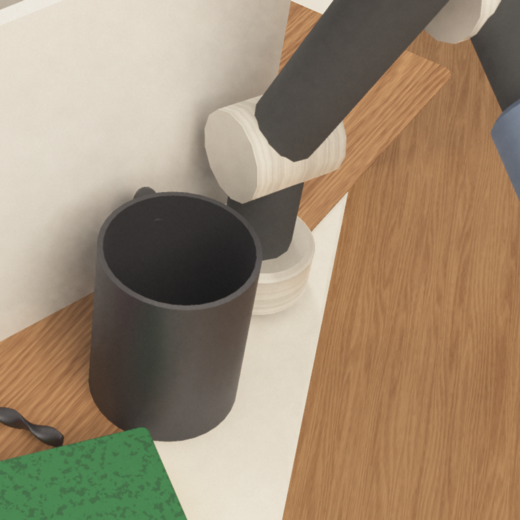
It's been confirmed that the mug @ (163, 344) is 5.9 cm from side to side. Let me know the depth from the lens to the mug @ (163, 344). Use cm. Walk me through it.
Actual span = 5.9 cm (from the question)
Edge pixels: (93, 302), (248, 331)
Span in the image = sqrt((248 - 93)**2 + (331 - 302)**2) = 158 px
Focal length ~ 1310 px
Distance from the camera = focal length * actual span / span in the image = 1310 * 5.9 / 158 = 48.9 cm
